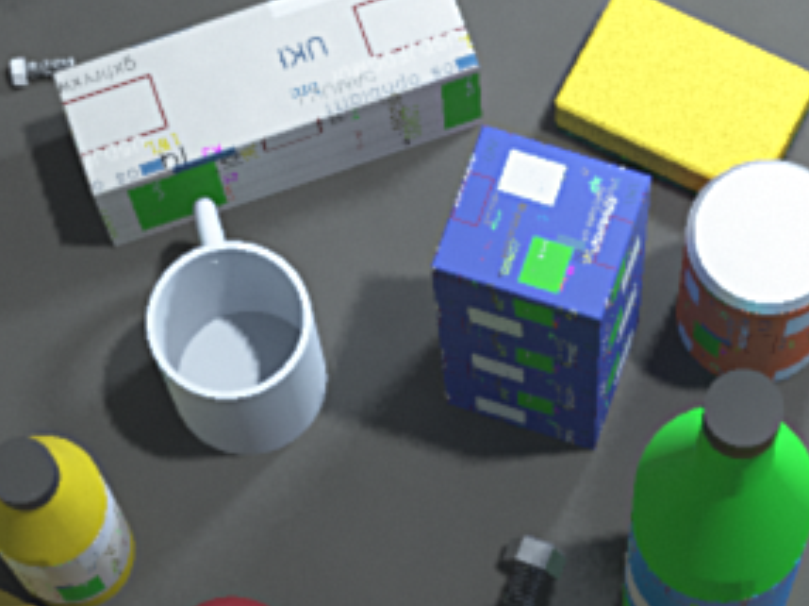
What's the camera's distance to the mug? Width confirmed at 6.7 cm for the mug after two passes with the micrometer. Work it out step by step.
Physical size ≈ 6.7 cm, as given
Edges: (156, 357), (305, 297)
Size in pixels = sqrt((305 - 156)^2 + (357 - 297)^2) = 161 px
Focal length ≈ 2830 px
Depth = focal length * physical size / size in pixels = 2830 * 6.7 / 161 = 117.8 cm
